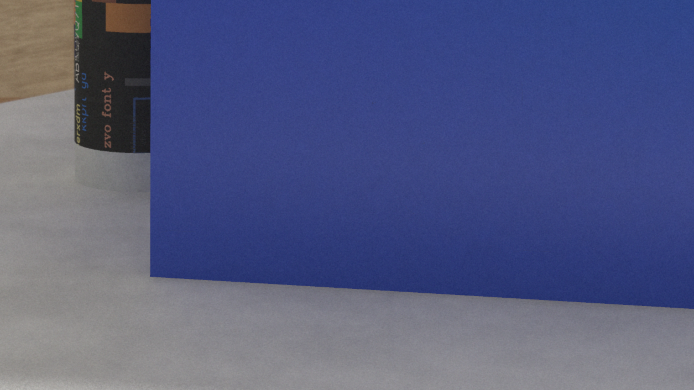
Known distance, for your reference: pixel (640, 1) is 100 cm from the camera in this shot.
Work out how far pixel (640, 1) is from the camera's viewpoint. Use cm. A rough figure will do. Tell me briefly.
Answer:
Depth: 100 cm.
